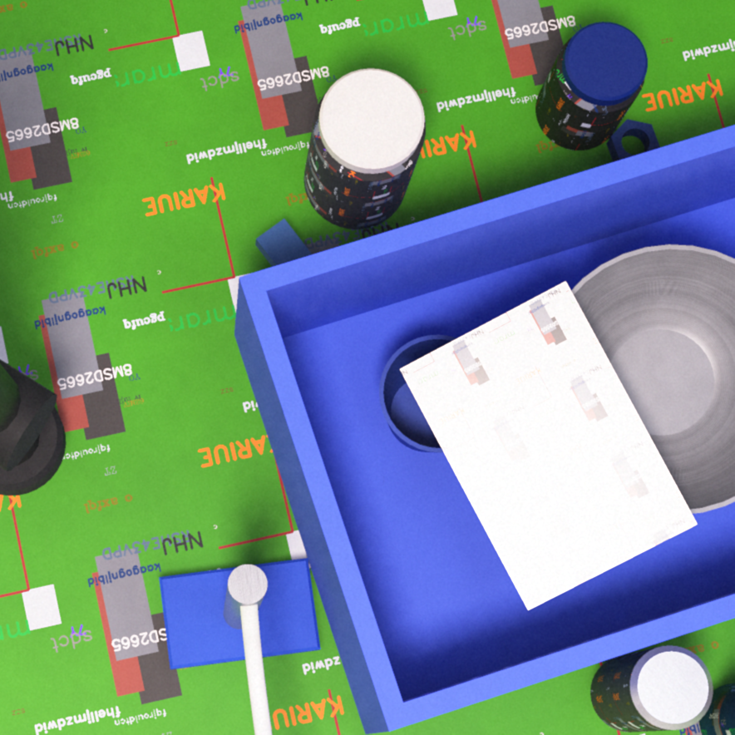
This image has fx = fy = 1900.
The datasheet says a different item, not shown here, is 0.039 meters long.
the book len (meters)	0.18
